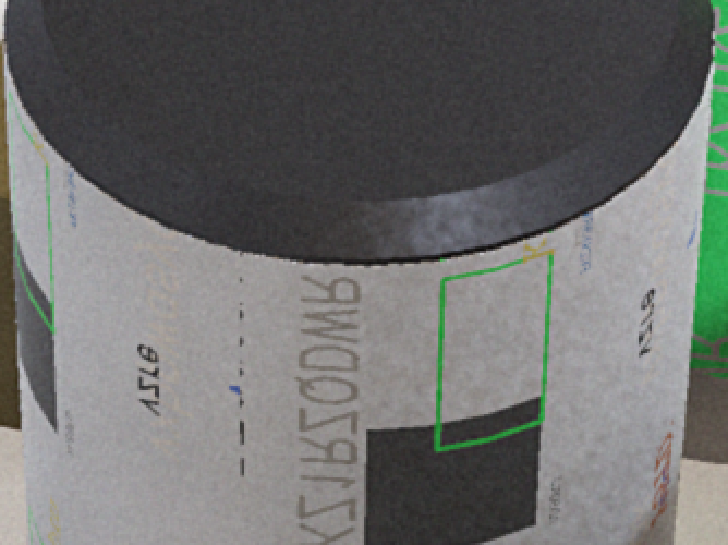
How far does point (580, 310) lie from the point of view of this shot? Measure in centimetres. roughly 50 cm
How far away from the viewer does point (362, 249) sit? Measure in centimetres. roughly 48 cm
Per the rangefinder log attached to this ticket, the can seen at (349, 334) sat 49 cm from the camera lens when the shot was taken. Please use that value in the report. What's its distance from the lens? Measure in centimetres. 49 cm
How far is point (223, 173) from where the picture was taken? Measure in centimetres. roughly 49 cm
